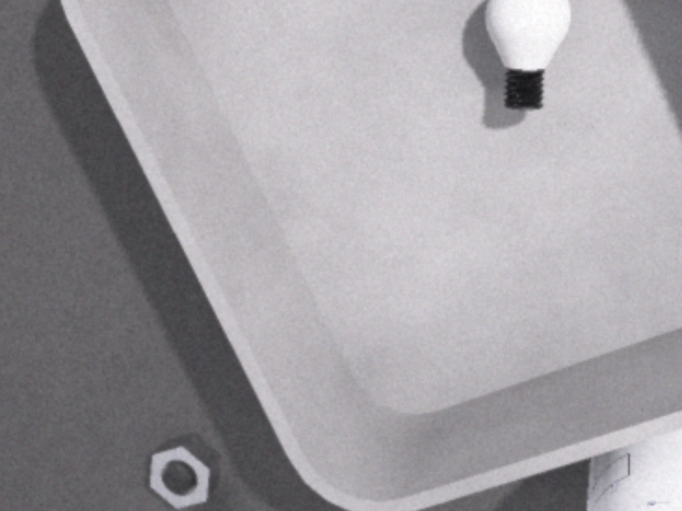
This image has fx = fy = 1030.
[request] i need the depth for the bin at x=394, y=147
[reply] 0.384 metres
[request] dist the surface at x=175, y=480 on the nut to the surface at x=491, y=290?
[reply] 0.164 metres
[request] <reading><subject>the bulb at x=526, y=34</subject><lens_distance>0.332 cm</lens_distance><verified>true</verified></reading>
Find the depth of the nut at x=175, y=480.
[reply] 0.451 metres
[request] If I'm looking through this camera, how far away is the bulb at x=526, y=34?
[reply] That 0.332 cm doesn't fit this picture. I'd estimate 0.332 metres.
